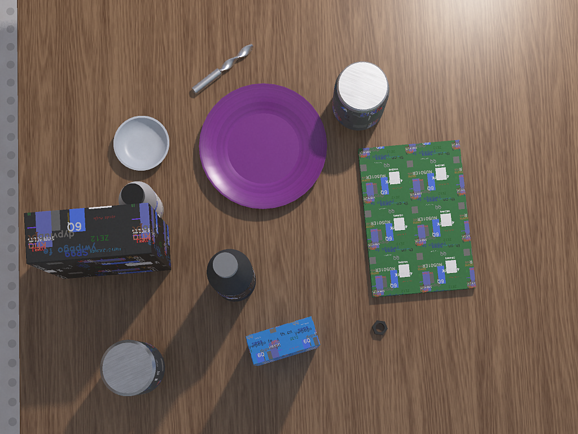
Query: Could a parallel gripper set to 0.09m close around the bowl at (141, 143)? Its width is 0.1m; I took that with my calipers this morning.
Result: nope
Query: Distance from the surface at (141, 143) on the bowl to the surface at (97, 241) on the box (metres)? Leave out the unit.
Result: 0.34
